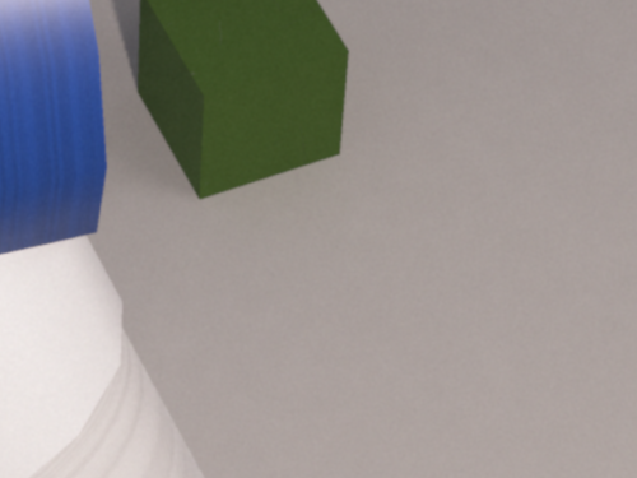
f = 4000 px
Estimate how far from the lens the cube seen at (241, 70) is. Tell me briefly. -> Maybe 35.5in.
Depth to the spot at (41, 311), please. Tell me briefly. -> About 21.1in.
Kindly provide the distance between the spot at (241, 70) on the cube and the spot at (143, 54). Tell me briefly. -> About 1.5in, straight-line.
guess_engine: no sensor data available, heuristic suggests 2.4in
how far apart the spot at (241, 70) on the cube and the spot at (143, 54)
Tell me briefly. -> About 1.5in apart.
